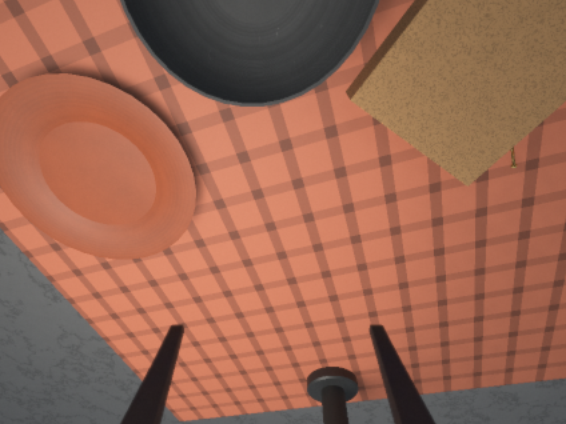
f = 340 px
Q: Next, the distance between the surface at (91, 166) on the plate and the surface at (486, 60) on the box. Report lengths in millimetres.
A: 402 millimeters
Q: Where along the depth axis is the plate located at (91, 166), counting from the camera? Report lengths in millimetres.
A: 382 millimeters
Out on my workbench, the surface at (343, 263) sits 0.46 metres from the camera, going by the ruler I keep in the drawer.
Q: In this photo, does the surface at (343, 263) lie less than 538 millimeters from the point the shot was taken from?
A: yes
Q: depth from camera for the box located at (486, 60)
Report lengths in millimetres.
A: 295 millimeters
